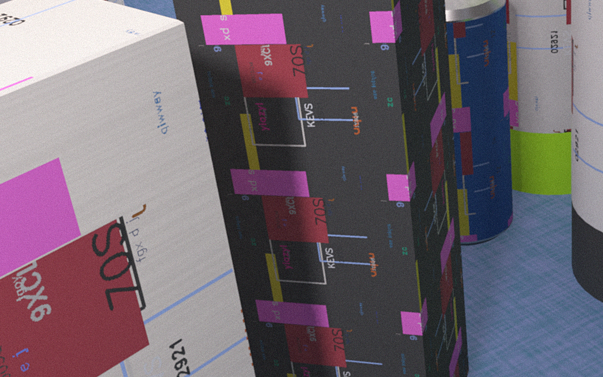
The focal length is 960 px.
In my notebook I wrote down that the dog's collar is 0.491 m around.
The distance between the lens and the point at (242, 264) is 0.344 m.
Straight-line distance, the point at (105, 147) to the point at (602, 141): 0.27 m.
